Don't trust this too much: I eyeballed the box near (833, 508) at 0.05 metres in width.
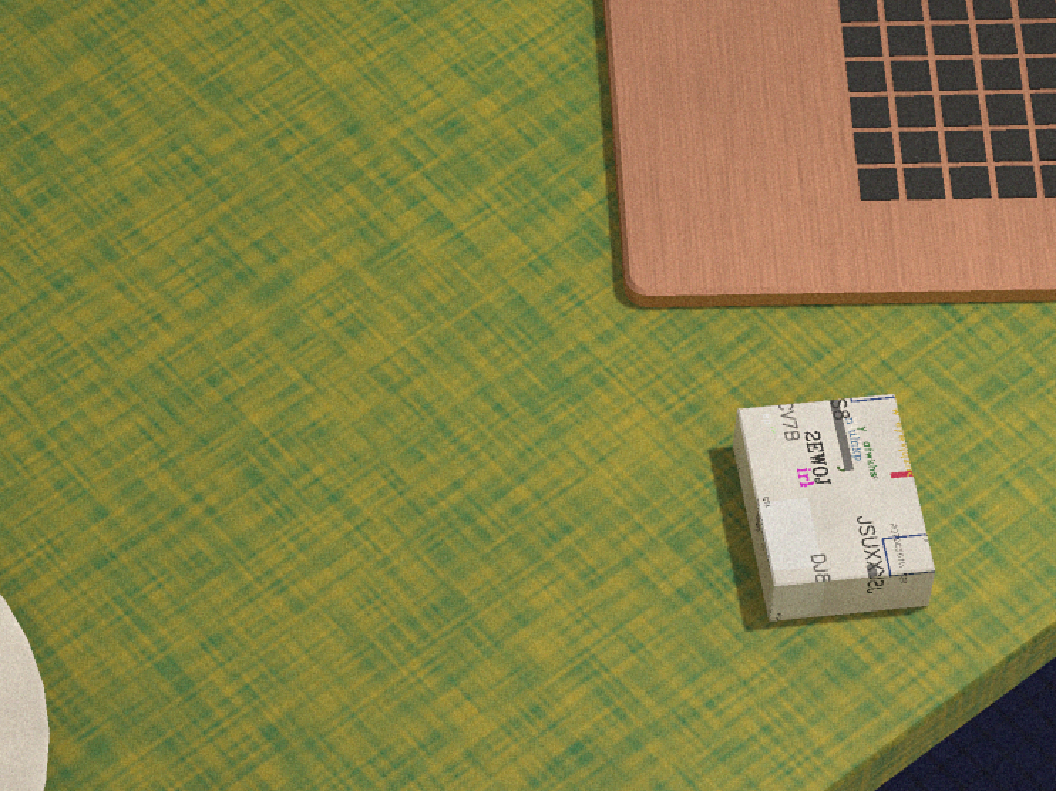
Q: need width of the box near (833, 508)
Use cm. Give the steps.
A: Distance ≈ 190.2 cm
Endpoints: (749, 524), (916, 490)
Size in the image = √((916 − 749)² + (524 − 490)²) = 170 px
Focal length ≈ 4840 px
True size = distance × size in the image ÷ focal length = 190.2 × 170 ÷ 4840 = 6.7 cm
